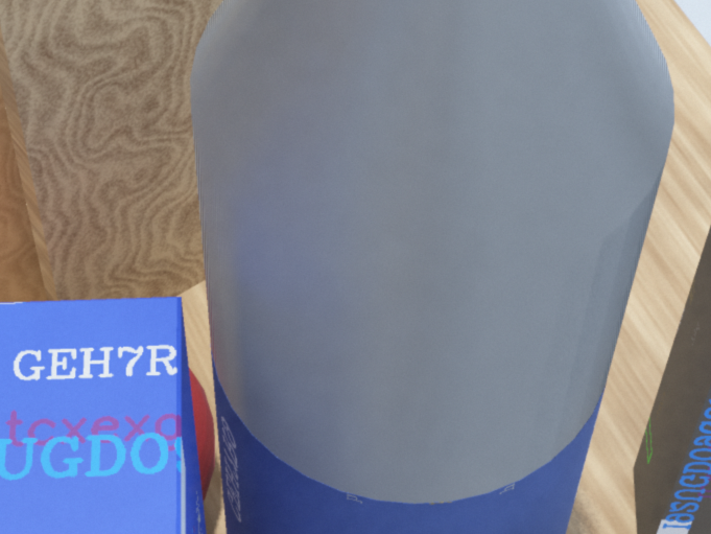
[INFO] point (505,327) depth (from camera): 0.296 metres
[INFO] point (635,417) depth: 0.538 metres
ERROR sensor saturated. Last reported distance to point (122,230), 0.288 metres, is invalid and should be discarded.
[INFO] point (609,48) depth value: 0.279 metres
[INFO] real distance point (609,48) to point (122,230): 0.264 metres
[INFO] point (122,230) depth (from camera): 0.517 metres
